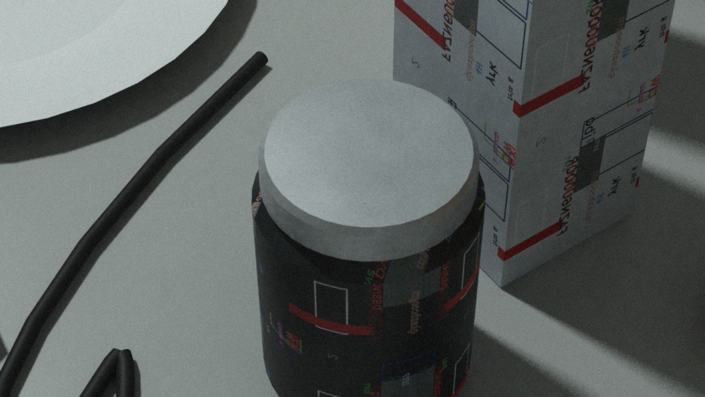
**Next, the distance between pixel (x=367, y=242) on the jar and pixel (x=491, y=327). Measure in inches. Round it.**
5 inches

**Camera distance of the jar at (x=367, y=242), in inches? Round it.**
17 inches

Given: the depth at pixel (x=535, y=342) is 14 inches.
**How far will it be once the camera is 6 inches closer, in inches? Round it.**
8 inches

